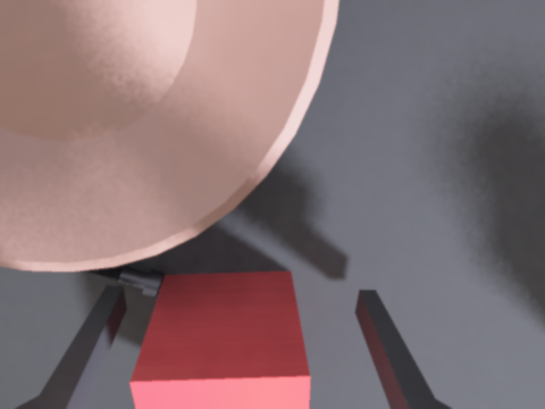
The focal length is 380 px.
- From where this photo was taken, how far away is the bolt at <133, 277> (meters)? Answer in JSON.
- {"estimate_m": 0.127}
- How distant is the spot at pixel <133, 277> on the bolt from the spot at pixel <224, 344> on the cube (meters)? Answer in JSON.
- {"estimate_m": 0.042}
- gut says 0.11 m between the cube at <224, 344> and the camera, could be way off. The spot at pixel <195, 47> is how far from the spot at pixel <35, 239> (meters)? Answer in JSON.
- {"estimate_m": 0.07}
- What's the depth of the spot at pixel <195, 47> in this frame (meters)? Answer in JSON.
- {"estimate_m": 0.099}
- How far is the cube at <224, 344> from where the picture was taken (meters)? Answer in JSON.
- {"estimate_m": 0.106}
